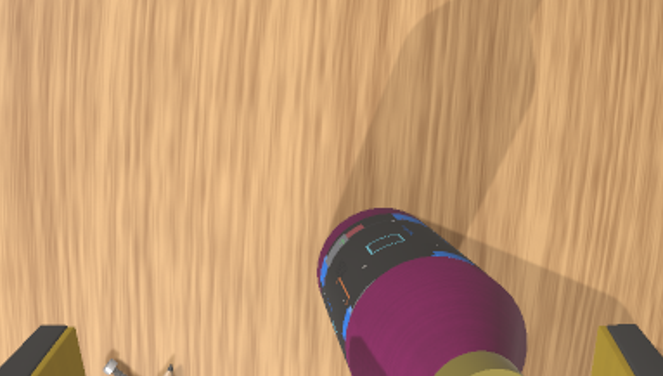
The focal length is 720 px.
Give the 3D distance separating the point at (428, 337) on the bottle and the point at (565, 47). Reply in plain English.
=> I get 18.6 centimeters.
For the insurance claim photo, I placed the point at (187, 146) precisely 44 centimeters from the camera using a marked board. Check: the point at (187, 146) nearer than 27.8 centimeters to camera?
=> No
